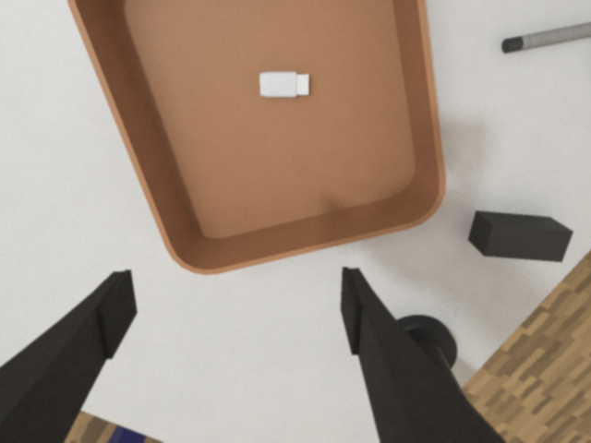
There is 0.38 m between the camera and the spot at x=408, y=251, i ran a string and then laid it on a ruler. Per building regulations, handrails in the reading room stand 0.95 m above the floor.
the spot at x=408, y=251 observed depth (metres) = 0.38
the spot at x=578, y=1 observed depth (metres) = 0.31
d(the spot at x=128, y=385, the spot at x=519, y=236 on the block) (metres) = 0.38
